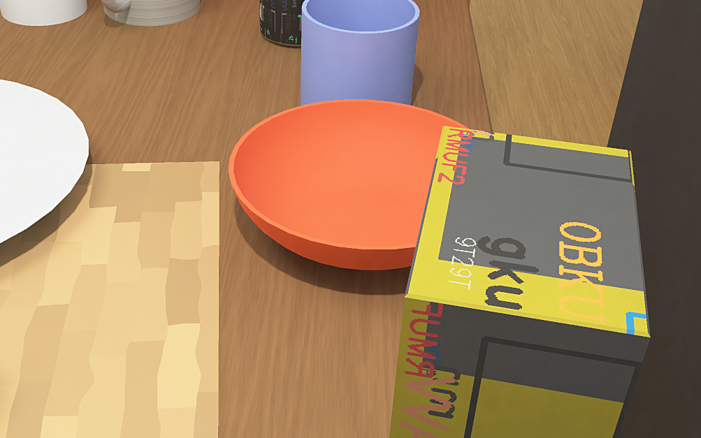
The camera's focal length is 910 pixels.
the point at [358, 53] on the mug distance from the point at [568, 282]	41 cm
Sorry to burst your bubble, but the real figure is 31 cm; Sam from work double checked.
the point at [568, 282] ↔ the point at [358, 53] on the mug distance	31 cm
